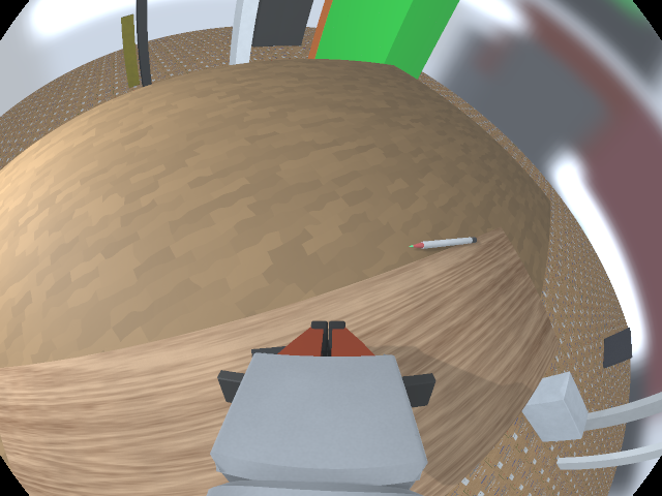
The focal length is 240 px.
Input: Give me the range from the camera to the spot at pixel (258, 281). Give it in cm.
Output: 17.7 centimeters.
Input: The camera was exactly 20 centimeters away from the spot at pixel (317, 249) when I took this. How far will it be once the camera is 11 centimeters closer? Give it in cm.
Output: 9 centimeters.
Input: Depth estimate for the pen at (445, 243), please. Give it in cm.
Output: 23.8 centimeters.
